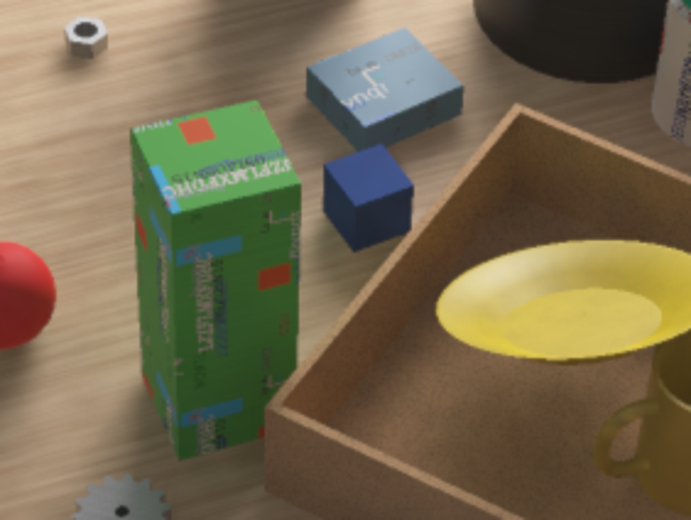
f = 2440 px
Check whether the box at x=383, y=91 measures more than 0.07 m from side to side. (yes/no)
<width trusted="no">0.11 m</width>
yes
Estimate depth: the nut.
1.67 m
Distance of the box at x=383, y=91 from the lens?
1.62 m
